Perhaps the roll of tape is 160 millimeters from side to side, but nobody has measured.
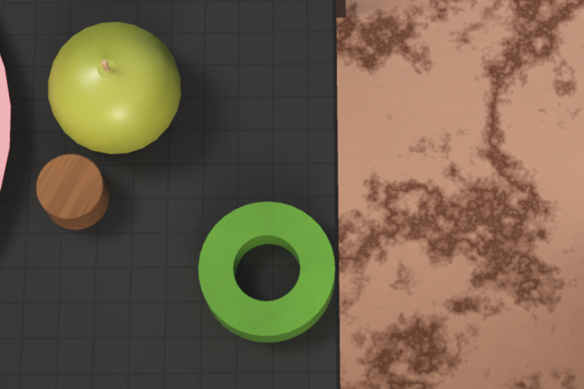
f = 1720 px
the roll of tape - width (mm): 64
